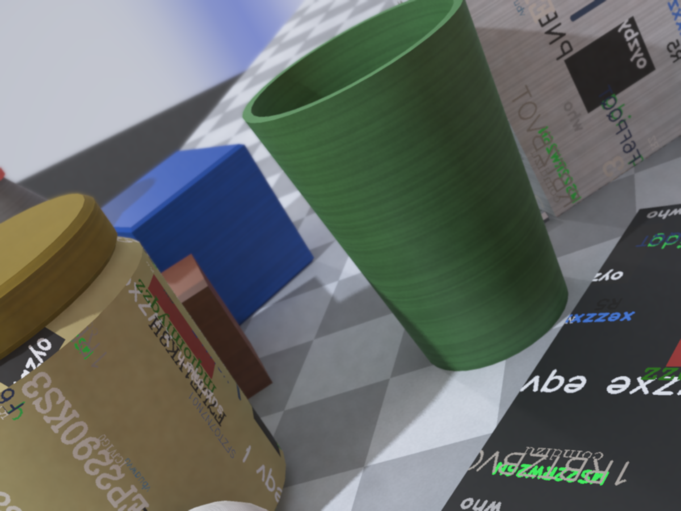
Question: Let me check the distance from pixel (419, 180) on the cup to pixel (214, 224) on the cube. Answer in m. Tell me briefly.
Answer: The distance is about 0.164 metres.

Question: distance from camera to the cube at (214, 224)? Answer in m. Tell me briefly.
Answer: Depth: 0.415 metres.

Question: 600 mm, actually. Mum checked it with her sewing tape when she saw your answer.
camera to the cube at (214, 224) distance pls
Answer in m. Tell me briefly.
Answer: The stated value is 0.6 metres.

